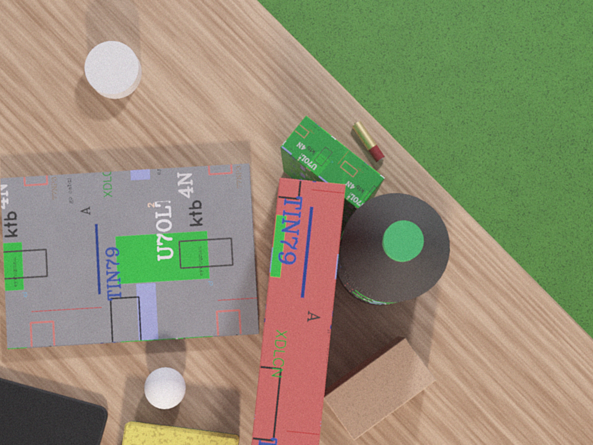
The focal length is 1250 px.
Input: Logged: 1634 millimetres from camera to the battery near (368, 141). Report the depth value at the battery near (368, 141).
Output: Using the given value, 1634 millimetres.
